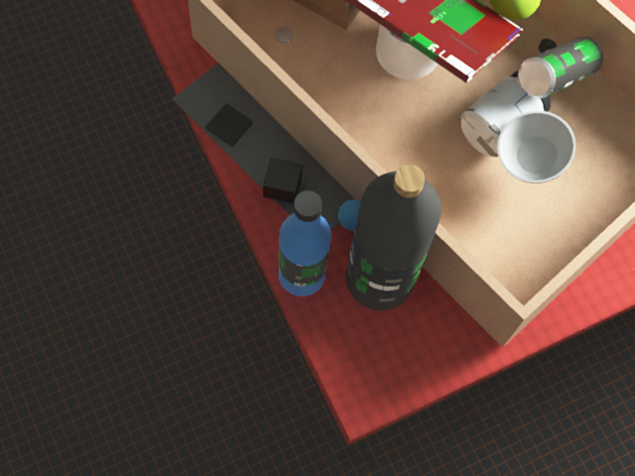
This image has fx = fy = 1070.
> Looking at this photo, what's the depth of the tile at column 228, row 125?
Close to 144 cm.
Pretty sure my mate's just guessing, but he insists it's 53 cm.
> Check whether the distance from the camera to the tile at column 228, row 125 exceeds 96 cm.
yes
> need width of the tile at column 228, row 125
I'd say 5 cm.
